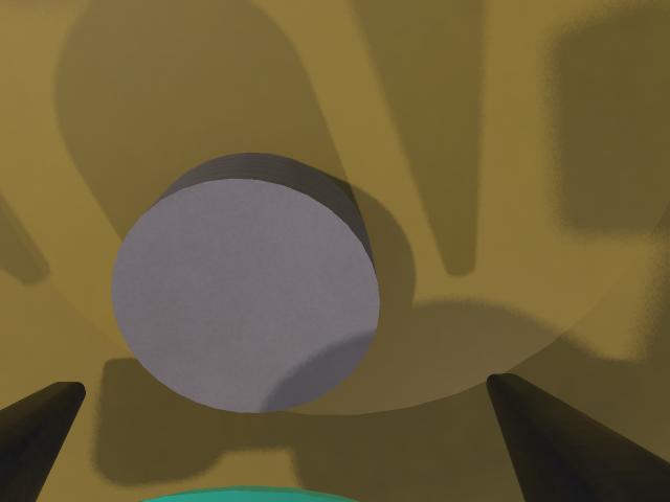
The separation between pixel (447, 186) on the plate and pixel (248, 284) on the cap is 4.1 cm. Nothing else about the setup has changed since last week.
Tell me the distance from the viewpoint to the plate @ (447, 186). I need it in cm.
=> 9.9
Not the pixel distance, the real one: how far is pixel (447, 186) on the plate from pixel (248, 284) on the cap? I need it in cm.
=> 4.1
